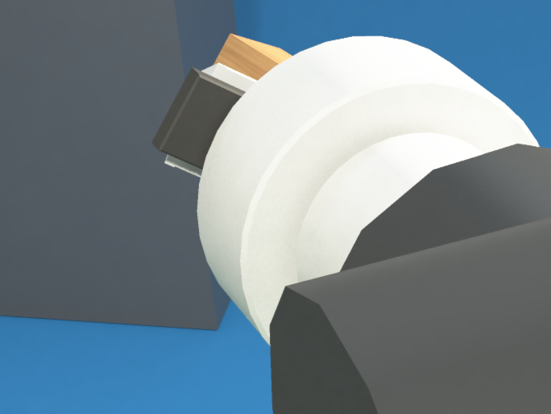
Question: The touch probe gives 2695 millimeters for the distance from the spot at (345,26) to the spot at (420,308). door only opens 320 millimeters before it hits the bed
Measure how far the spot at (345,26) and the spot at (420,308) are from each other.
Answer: 2695 millimeters

